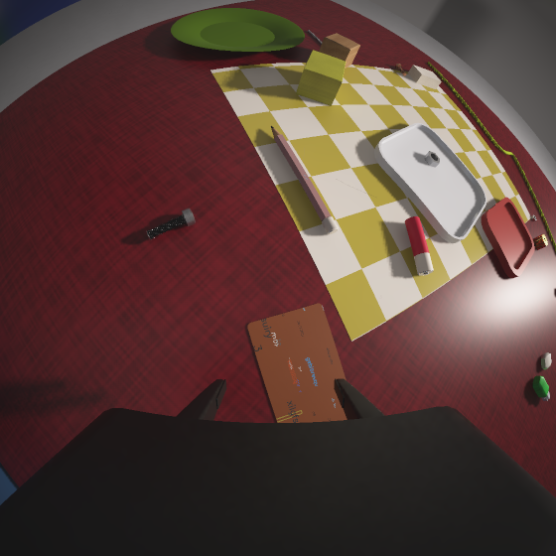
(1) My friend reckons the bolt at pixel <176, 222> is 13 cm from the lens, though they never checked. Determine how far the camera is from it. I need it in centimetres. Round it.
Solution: about 18 cm
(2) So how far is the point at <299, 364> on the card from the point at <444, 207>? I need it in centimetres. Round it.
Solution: about 22 cm
